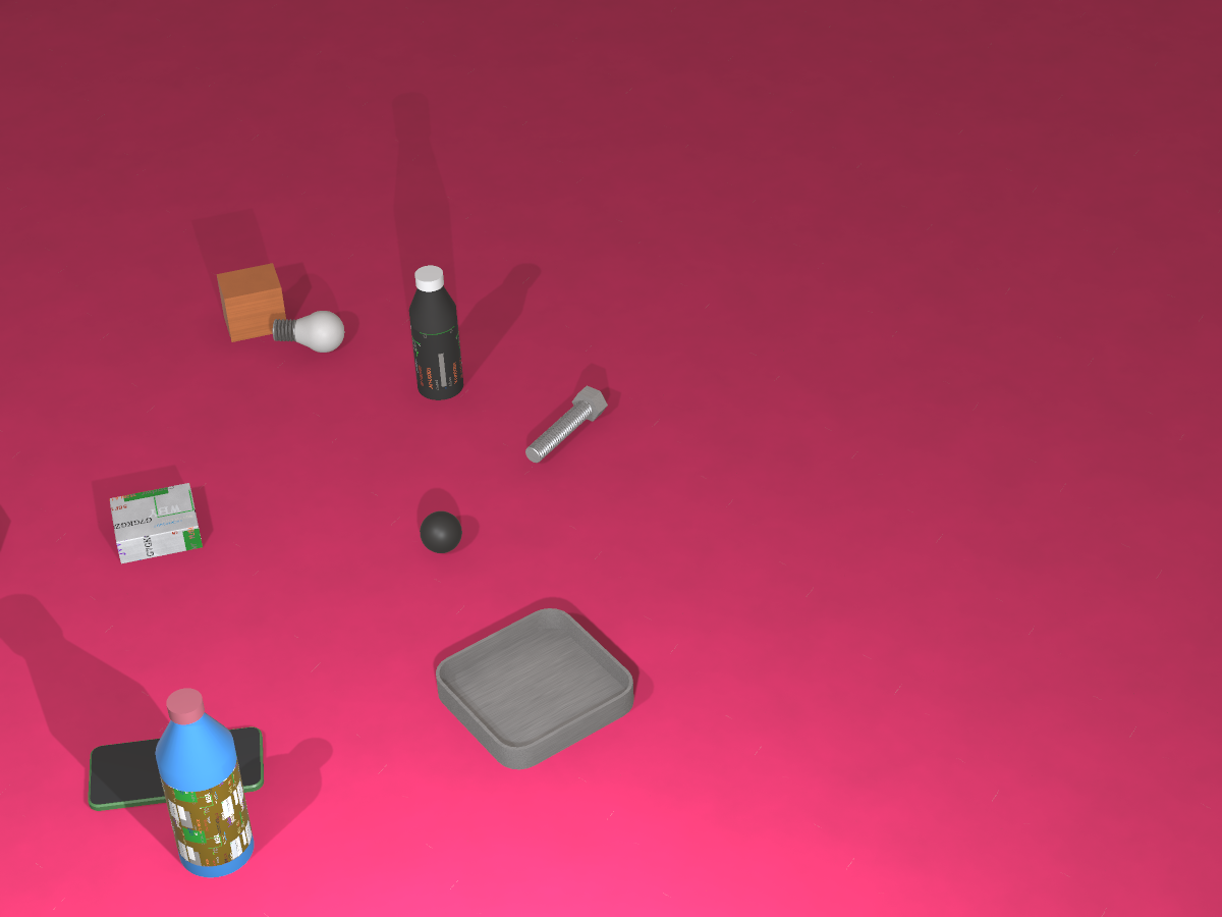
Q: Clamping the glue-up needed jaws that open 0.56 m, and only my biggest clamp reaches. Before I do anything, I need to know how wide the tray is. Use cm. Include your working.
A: Distance from the camera ~ 217.0 cm
Edges: (465, 726), (604, 648)
Size in pixels = sqrt((604 - 465)**2 + (726 - 648)**2) = 159 px
Focal length ~ 2310 px
Physical size = distance from the camera * size in pixels / focal length = 217.0 * 159 / 2310 = 14.9 cm
